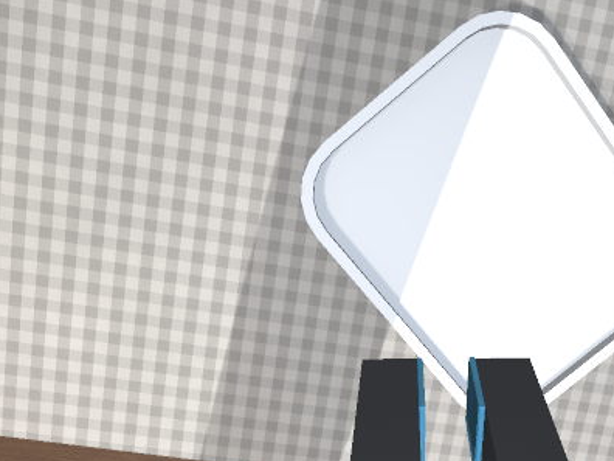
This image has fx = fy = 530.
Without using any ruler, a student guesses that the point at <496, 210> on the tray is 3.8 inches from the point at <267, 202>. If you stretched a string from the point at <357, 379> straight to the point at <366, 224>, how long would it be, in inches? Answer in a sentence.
The distance is about 4.6 inches.

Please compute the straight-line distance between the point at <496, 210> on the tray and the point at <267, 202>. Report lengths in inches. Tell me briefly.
6.4 inches

